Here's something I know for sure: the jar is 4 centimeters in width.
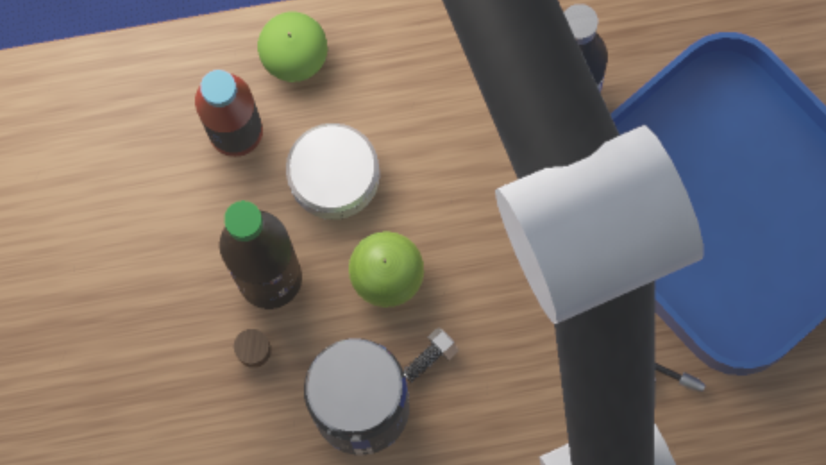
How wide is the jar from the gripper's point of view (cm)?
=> 4 centimeters
